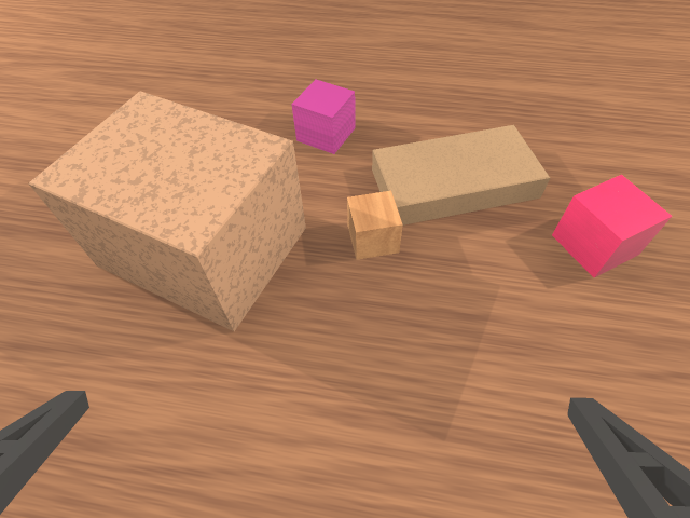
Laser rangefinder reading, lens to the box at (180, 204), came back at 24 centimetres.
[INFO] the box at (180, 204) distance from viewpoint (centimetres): 24
